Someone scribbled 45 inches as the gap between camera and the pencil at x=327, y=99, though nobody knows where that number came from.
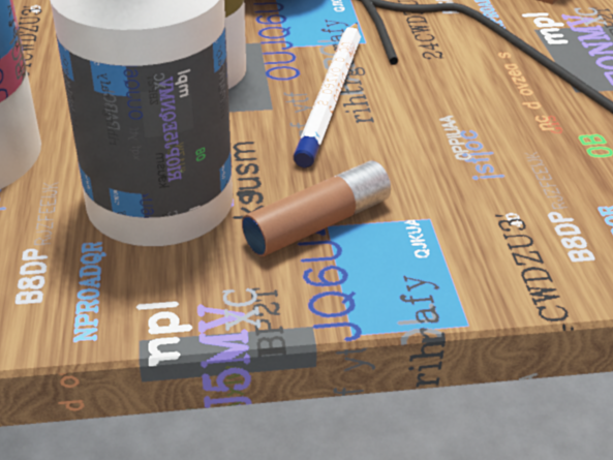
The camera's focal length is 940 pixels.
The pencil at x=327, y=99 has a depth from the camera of 18 inches.
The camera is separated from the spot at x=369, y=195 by 15.5 inches.
